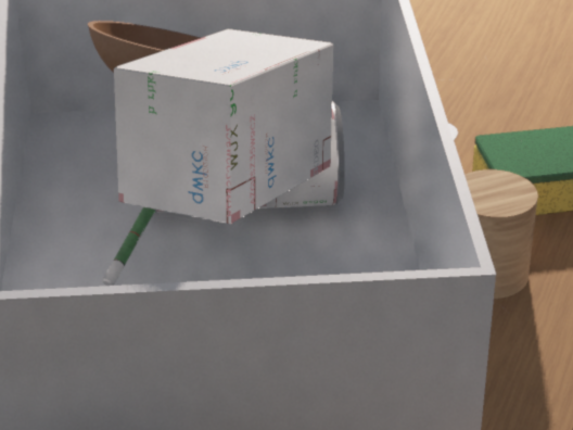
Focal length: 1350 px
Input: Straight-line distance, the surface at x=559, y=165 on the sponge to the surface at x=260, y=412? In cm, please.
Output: 30.7 cm
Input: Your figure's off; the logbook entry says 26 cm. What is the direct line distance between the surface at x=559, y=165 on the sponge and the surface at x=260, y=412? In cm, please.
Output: 26 cm
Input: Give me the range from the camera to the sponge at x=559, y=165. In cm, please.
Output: 72.8 cm
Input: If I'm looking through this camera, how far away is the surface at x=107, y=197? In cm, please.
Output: 75 cm
